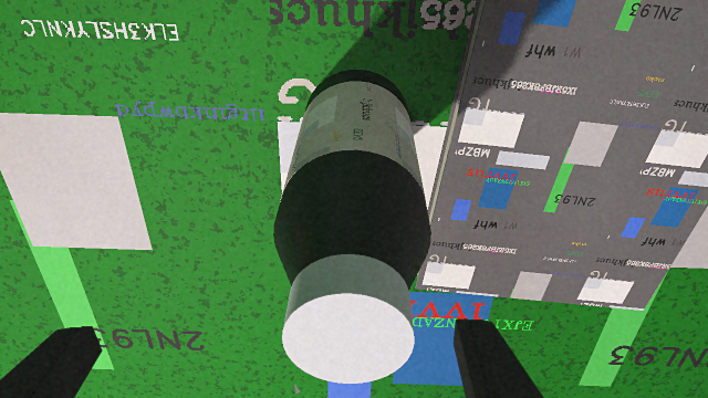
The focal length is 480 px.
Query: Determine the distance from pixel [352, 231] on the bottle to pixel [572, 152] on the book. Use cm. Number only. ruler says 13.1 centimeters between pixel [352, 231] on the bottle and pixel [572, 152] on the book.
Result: 13.1
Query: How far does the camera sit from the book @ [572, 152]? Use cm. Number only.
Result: 20.5
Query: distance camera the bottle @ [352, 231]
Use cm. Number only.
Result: 11.8
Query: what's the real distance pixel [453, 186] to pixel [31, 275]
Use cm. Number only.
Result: 23.6
